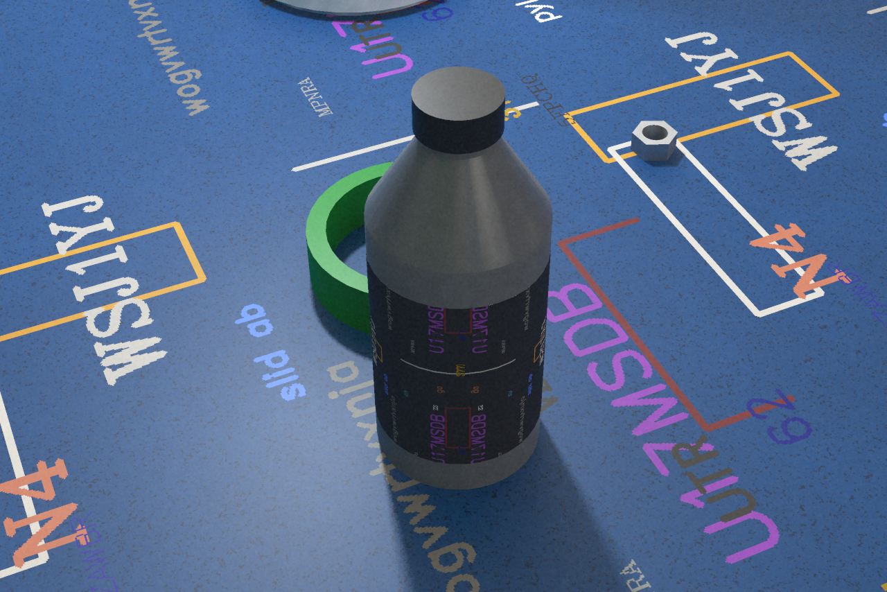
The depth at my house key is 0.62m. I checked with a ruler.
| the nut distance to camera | 0.667m |
